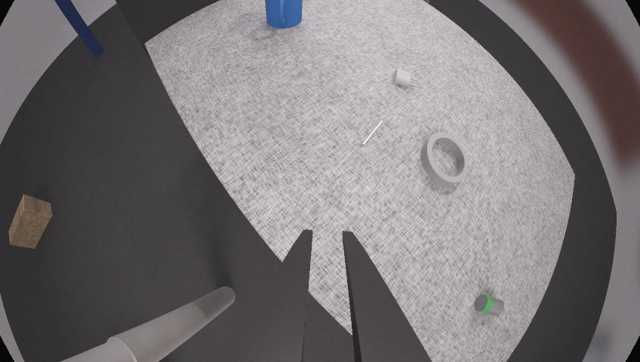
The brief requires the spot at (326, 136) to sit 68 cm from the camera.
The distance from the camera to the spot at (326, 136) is 36.1 cm.
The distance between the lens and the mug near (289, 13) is 39.8 cm.
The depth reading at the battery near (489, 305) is 26.6 cm.
